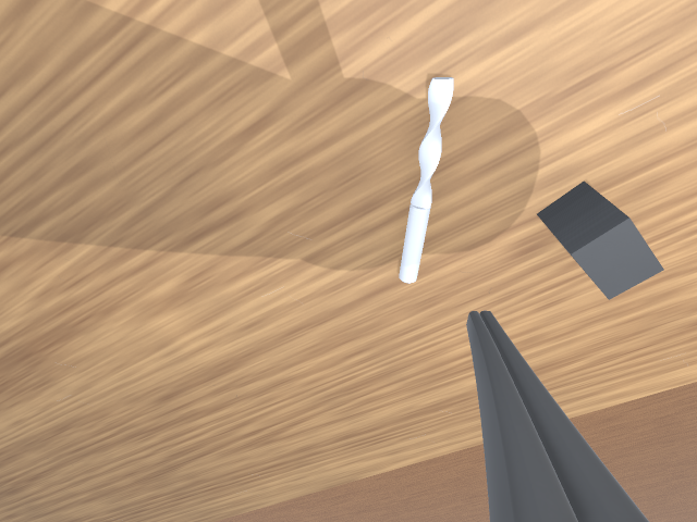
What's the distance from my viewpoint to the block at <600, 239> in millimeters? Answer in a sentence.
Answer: The range from the camera to the block at <600, 239> is 164 millimetres.
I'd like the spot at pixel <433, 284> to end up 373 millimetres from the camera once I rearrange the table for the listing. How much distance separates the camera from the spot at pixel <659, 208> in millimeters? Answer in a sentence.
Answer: The camera is separated from the spot at pixel <659, 208> by 198 millimetres.
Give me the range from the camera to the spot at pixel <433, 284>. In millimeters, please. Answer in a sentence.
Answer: Relative to the camera, the spot at pixel <433, 284> sits at a depth of 227 millimetres.
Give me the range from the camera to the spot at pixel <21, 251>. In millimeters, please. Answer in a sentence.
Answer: The distance from the camera to the spot at pixel <21, 251> is 207 millimetres.
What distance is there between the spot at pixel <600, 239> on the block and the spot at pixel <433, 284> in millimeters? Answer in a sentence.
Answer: Measured point to point, the spot at pixel <600, 239> on the block and the spot at pixel <433, 284> are 89 millimetres apart.
